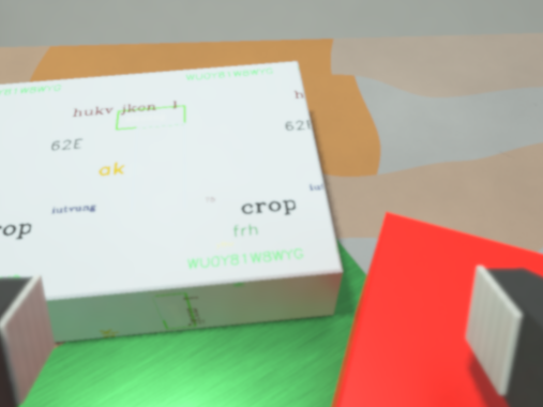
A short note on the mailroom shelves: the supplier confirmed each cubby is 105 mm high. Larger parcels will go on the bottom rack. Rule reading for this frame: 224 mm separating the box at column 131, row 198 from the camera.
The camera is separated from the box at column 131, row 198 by 224 mm.
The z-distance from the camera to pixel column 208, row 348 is 230 mm.
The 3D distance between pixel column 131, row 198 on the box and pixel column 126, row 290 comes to 44 mm.
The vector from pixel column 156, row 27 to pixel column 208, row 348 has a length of 1785 mm.
